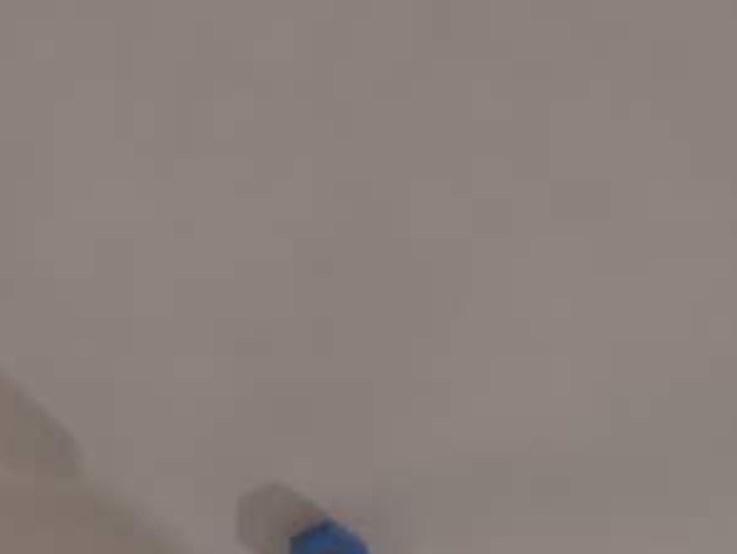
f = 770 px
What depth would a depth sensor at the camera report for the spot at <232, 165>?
15.7 cm
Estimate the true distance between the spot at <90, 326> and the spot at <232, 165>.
4.4 cm
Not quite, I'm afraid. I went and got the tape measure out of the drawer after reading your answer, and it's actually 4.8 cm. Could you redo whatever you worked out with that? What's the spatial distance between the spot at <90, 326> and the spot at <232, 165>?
4.8 cm
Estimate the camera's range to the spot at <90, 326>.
16.6 cm
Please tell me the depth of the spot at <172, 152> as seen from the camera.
16.8 cm
